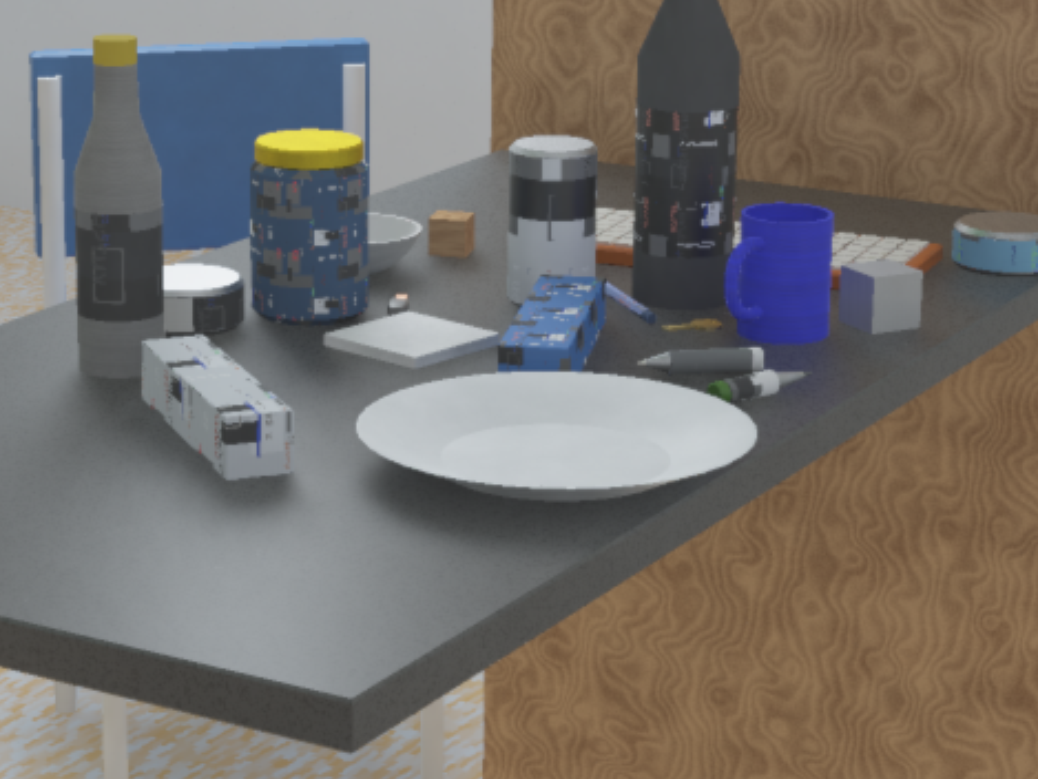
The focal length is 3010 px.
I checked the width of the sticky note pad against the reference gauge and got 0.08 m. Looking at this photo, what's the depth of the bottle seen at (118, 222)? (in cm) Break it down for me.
Actual size ≈ 5.7 cm
Edge pixels: (76, 206), (160, 204)
Size in pixels = sqrt((160 - 76)^2 + (206 - 204)^2) = 84 px
Distance from the camera = focal length * actual size / size in pixels = 3010 * 5.7 / 84 = 204.2 cm
